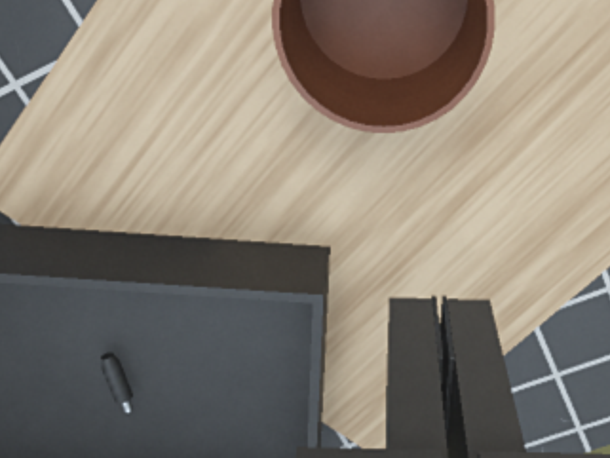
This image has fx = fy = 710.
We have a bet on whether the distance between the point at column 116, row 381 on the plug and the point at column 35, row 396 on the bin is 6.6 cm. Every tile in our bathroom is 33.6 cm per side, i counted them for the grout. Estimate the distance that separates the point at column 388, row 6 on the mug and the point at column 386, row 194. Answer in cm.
10.7
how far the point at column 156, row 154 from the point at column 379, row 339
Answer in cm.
17.9
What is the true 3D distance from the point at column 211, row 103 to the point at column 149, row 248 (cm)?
9.2
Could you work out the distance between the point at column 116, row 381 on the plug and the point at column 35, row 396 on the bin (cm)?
6.8
